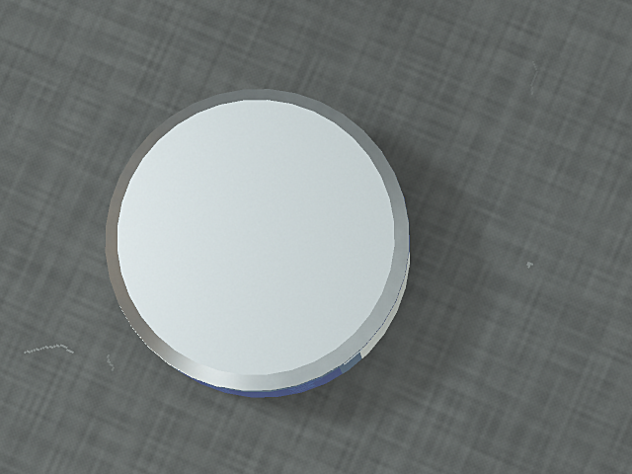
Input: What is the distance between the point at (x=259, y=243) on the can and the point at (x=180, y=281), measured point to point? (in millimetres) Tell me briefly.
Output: Roughly 24 mm.
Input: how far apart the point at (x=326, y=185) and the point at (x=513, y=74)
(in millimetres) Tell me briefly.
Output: About 75 mm apart.
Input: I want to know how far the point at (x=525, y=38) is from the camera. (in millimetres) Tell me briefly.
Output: 606 mm or so.
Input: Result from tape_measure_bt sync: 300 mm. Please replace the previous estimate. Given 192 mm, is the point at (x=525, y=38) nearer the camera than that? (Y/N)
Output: N
